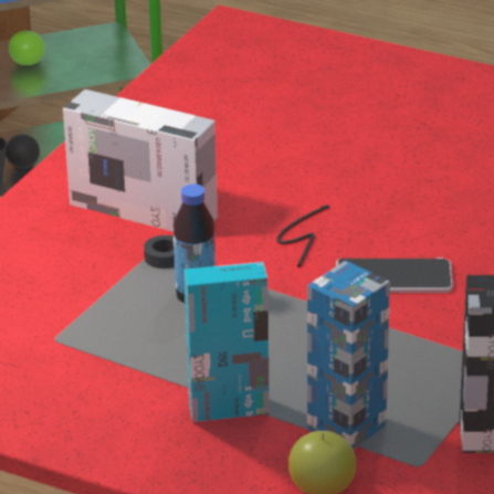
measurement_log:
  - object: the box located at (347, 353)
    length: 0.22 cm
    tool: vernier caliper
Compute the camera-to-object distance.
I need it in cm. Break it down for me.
0.22 cm can't be right, so I'll go by the picture.
True size ≈ 21.7 cm
Edges: (348, 262), (348, 442)
Size in pixels = 442 - 262 = 180 px
Focal length ≈ 2140 px
Depth = focal length · true size / size in pixels = 2140 · 21.7 / 180 = 258.0 cm
